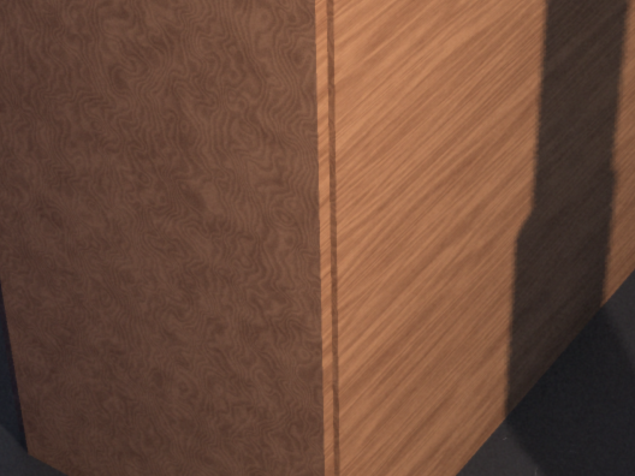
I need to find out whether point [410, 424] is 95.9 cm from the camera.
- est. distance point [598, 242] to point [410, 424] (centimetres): 20.7
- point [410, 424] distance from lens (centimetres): 112.3
